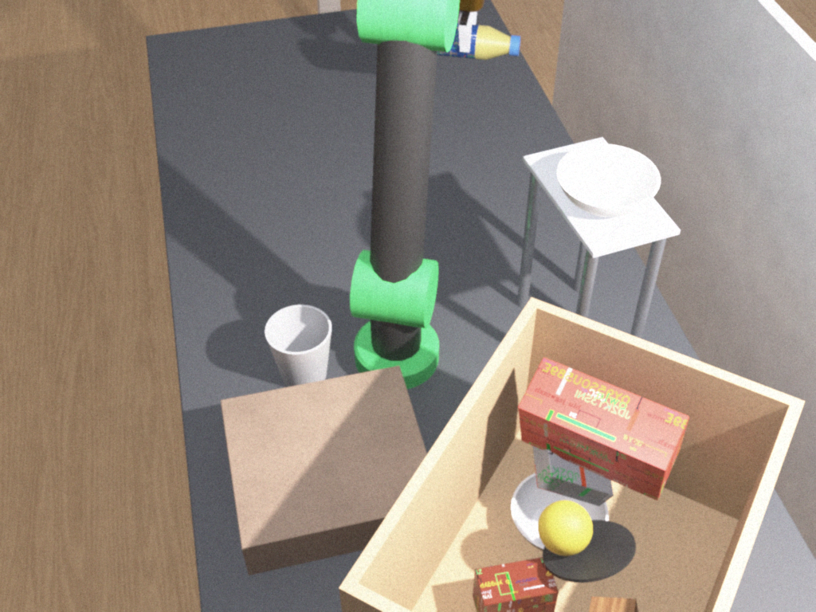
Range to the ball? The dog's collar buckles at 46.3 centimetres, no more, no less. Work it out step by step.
True size ≈ 5.5 cm
Endpoints: (538, 528), (592, 528)
Size in the image = 592 - 538 = 54 px
Focal length ≈ 980 px
Distance from the camera = focal length × true size / size in the image = 980 × 5.5 / 54 = 99.8 cm
